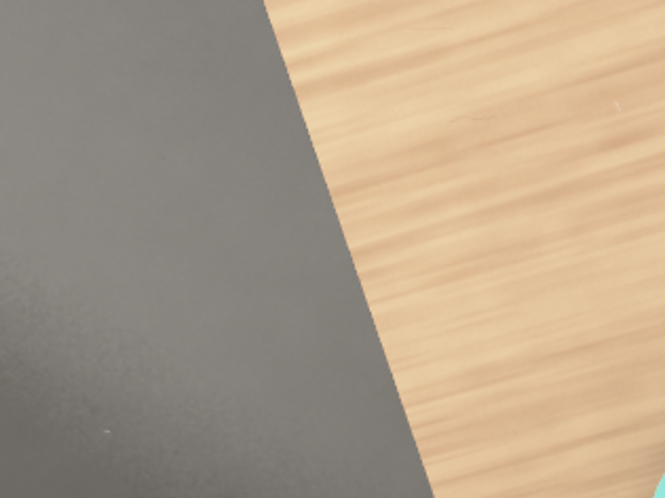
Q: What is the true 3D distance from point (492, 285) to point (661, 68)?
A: 7.9cm
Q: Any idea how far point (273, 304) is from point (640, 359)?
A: 11.4cm
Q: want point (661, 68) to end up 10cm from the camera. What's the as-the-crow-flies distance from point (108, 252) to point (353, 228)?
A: 7.1cm
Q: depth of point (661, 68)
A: 29.9cm
